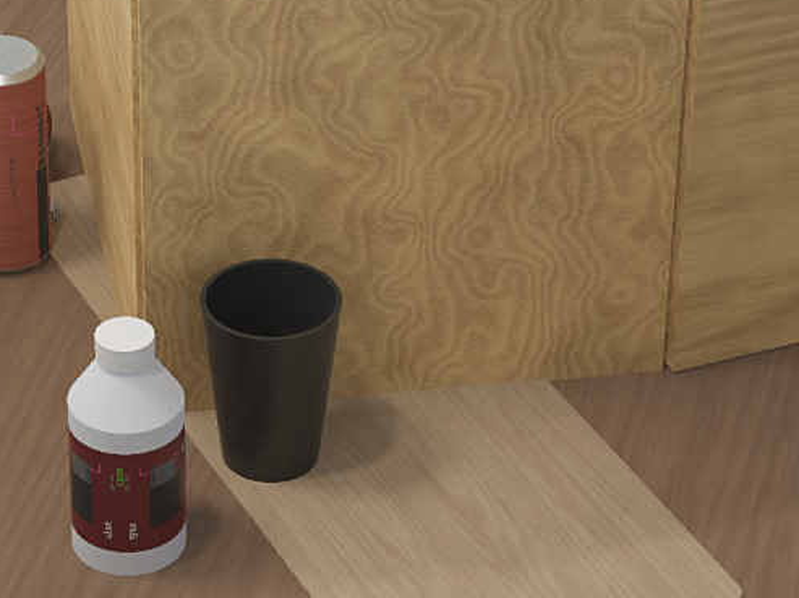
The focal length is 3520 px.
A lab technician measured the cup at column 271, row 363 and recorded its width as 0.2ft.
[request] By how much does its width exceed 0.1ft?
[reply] 0.1ft
